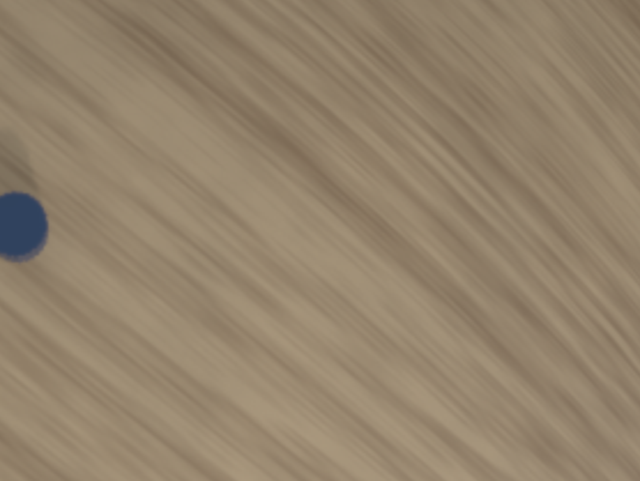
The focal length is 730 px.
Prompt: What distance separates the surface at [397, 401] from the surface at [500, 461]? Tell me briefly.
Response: ~2 inches

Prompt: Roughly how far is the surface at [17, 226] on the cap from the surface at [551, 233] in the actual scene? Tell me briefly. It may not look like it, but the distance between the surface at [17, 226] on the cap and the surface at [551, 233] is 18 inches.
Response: It comes to 18 inches.

